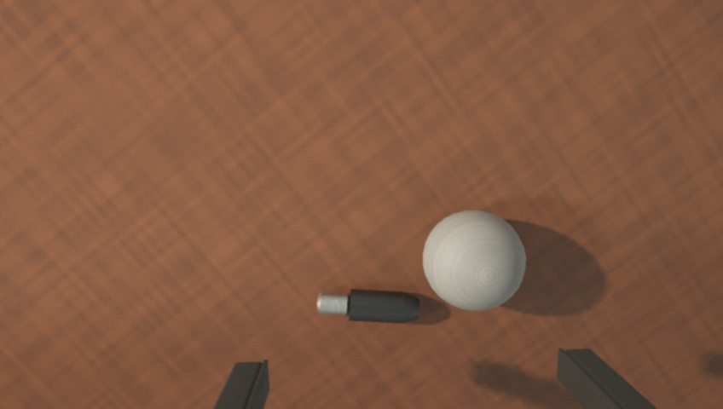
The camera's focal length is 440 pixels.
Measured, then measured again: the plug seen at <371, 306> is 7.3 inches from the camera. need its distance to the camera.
The depth is 7.3 inches.
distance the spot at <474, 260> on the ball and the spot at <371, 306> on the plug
I get 2 inches.
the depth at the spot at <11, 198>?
7.2 inches from the camera.
